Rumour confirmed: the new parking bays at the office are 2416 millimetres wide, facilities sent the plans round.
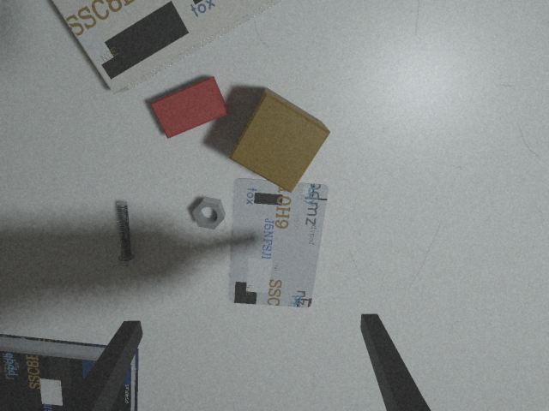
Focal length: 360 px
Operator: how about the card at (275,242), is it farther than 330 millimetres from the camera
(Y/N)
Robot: N.
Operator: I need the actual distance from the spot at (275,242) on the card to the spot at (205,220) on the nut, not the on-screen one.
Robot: About 45 millimetres.
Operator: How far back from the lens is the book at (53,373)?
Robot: About 241 millimetres.
